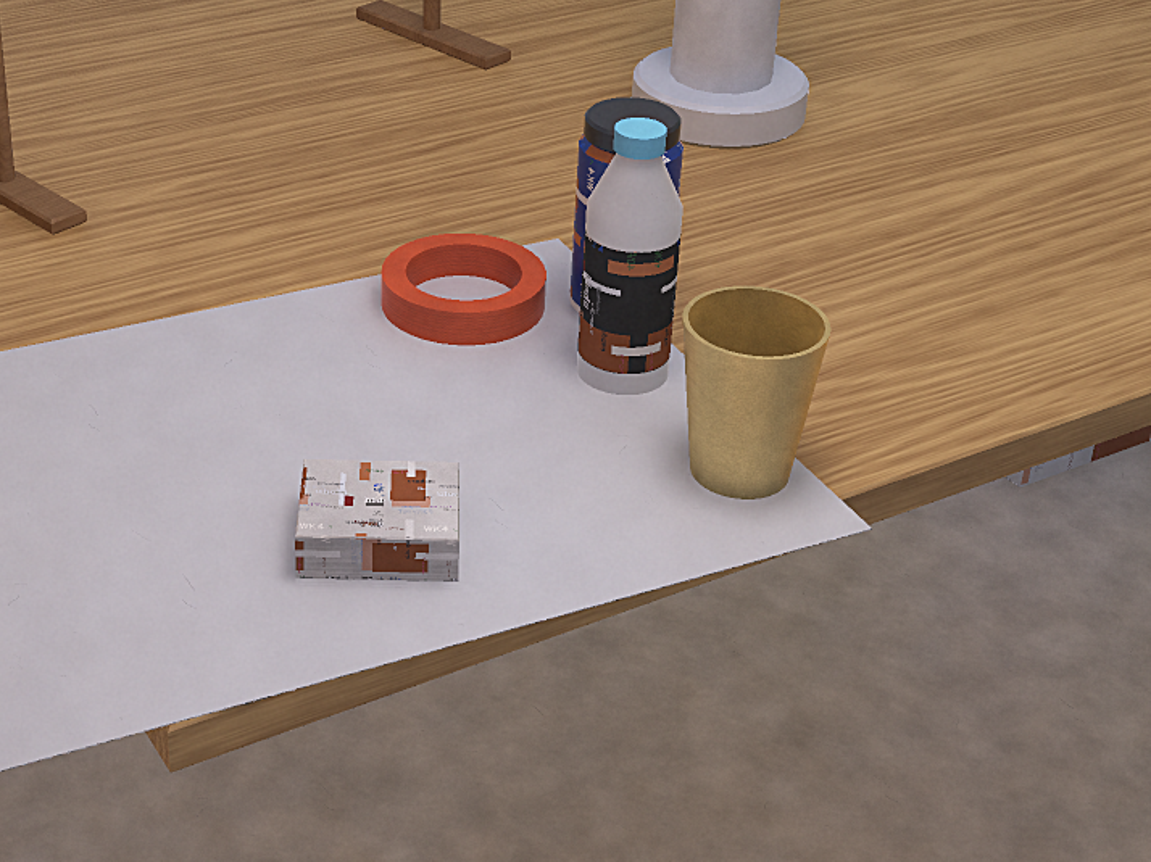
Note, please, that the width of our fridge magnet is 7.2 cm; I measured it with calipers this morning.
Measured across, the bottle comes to 5.5 cm.
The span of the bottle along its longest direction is 17.1 cm.
